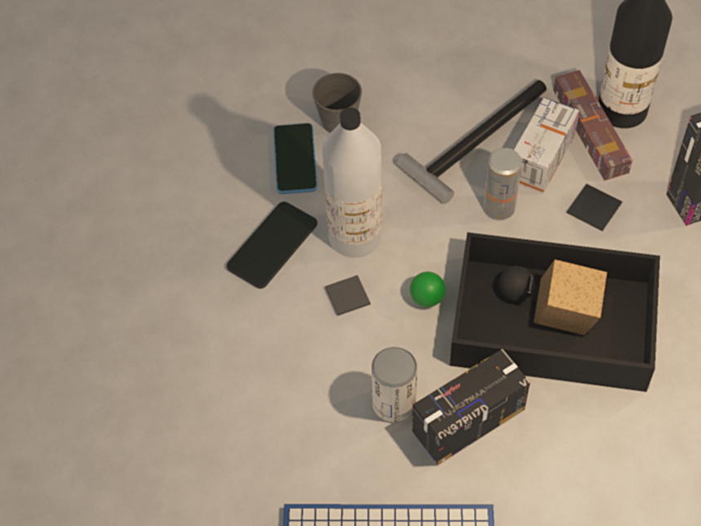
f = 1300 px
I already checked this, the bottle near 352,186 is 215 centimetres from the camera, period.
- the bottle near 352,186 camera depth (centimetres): 215
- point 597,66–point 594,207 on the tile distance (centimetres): 35
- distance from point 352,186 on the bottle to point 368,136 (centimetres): 9
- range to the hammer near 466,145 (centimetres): 243
